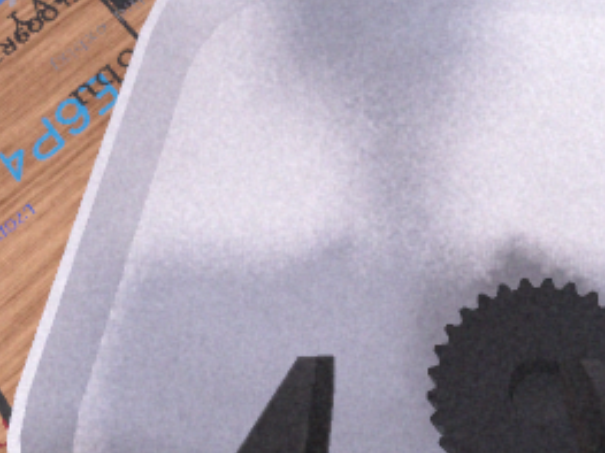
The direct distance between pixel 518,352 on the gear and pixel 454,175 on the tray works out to 5.5 cm.
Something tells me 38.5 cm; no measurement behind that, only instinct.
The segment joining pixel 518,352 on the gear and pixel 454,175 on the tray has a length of 5.5 cm.
